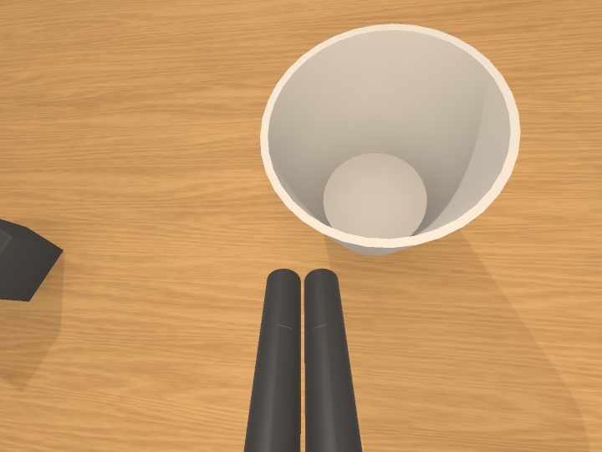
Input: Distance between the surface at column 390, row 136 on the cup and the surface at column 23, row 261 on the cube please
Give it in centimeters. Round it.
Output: 22 centimetres
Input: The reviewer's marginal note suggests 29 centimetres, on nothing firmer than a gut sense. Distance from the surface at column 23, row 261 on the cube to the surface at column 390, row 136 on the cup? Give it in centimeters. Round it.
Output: 22 centimetres
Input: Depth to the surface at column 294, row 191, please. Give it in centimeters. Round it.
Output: 14 centimetres
